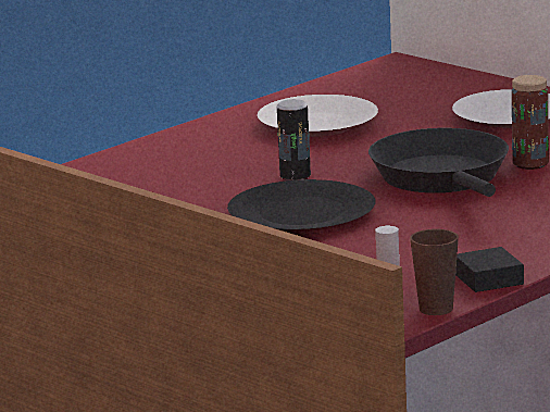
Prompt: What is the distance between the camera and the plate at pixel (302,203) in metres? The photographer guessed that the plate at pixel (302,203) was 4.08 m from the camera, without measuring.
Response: The plate at pixel (302,203) sits about 4.38 m away.

